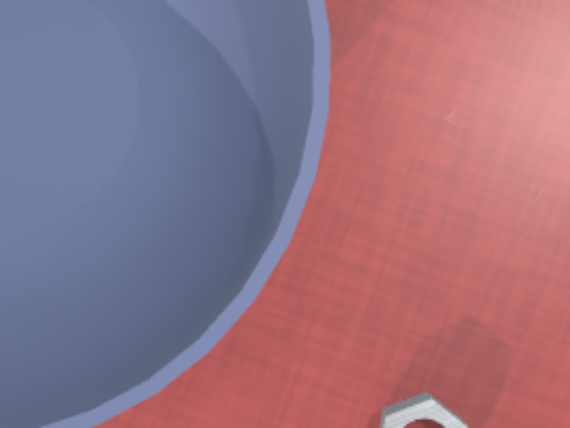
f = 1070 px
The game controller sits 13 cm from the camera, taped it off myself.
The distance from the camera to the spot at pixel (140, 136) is 25 cm.
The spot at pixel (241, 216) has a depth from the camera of 22 cm.
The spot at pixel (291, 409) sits 25 cm from the camera.
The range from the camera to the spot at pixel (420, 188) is 25 cm.
